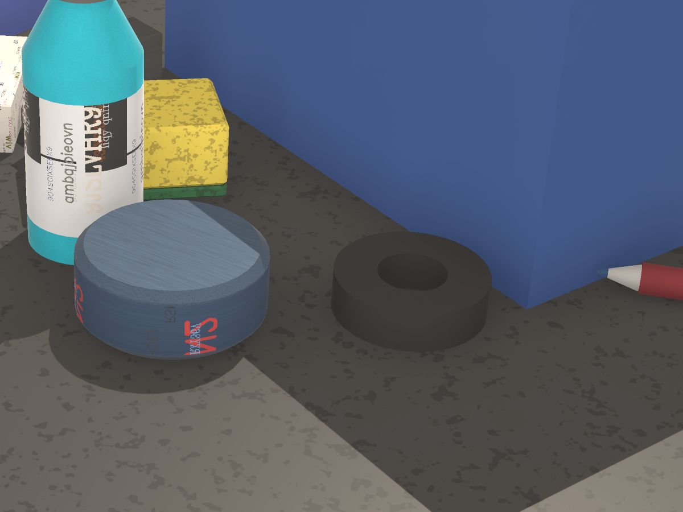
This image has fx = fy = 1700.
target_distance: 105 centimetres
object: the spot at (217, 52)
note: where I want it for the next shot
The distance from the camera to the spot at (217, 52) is 92 centimetres.
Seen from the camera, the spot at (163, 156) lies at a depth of 83 centimetres.
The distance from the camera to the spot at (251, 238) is 74 centimetres.
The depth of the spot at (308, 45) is 85 centimetres.
